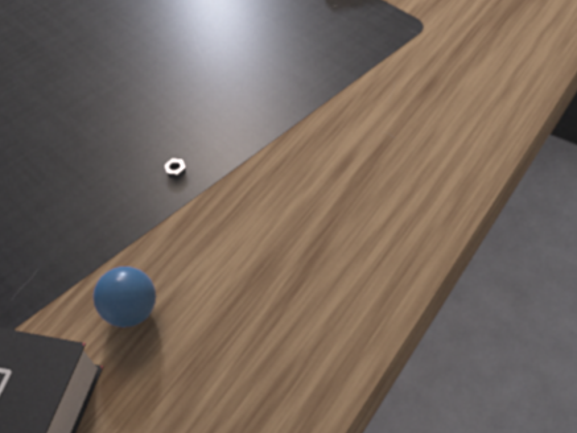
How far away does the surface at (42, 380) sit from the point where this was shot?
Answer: 249 mm
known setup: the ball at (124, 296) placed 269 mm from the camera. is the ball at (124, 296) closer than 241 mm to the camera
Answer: Nope
